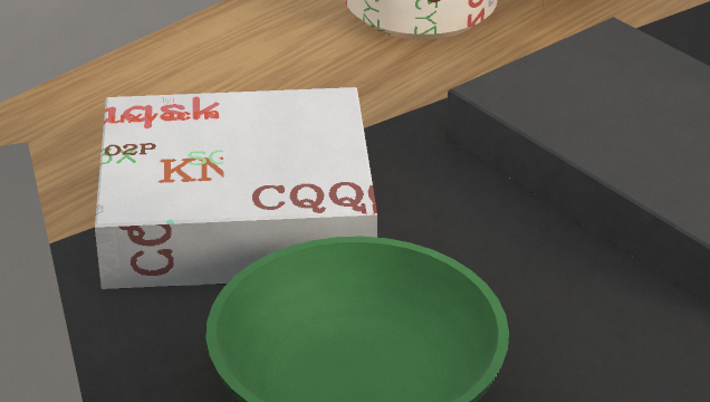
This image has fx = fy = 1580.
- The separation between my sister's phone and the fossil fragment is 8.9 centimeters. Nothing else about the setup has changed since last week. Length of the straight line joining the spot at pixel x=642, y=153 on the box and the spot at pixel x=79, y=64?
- 43.3 centimeters
